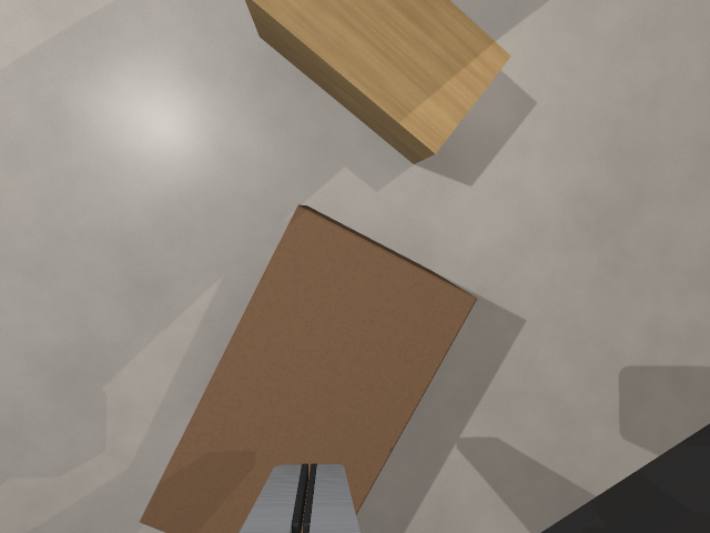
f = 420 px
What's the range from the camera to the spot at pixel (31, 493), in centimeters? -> 23.5 centimeters
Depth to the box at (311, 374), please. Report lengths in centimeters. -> 15.9 centimeters
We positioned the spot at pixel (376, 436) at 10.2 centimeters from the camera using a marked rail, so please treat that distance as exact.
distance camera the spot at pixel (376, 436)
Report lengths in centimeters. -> 10.2 centimeters
